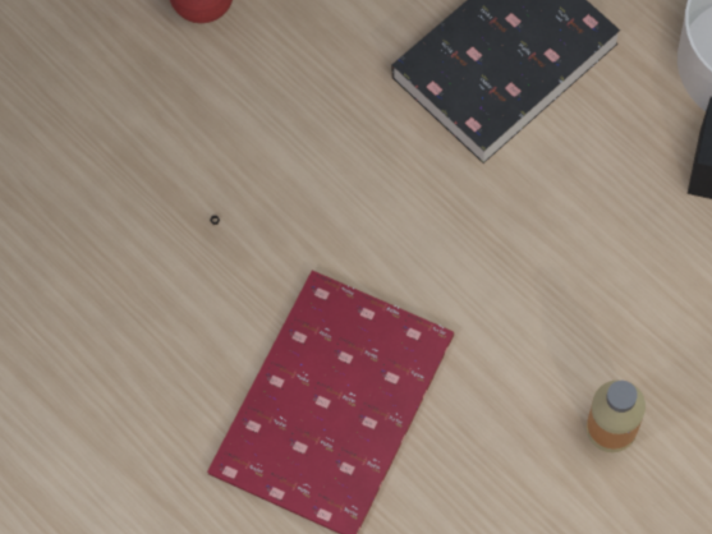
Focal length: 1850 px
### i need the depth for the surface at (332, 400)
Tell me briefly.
It's about 1.96 meters away.

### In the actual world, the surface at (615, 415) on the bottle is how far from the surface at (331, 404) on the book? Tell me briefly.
They're about 0.31 meters apart.

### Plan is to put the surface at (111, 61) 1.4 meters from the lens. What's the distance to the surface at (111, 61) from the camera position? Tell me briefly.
The camera is 2.13 meters from the surface at (111, 61).

